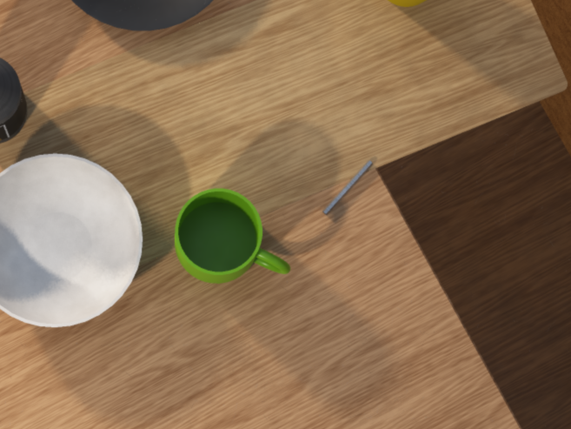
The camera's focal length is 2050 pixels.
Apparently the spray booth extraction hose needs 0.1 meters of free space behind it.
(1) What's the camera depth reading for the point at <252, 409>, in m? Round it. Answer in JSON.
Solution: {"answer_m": 2}
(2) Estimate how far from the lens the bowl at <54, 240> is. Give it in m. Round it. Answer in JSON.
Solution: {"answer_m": 2}
